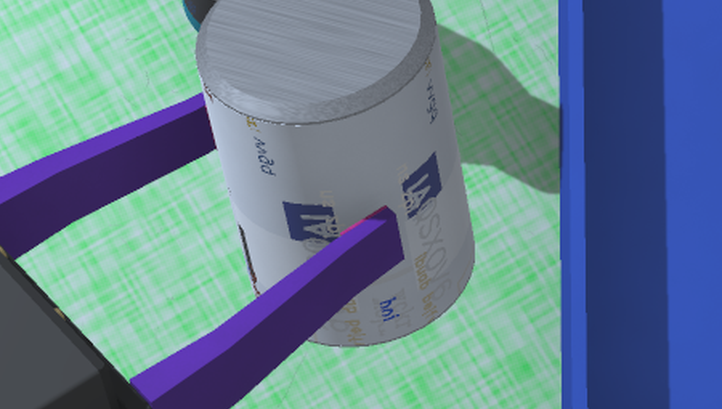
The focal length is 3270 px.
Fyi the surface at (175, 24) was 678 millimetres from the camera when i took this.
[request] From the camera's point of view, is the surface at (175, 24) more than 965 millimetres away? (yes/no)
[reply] No
